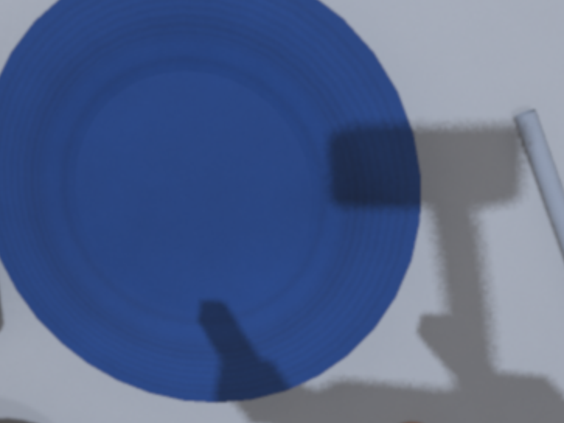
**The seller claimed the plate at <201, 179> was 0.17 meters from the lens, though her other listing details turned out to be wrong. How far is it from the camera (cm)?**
22.5 cm or so.

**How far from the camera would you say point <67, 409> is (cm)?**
26.9 cm or so.

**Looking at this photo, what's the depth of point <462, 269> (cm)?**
Somewhere near 22.8 cm.

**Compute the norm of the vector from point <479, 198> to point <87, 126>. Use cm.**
Close to 15.6 cm.

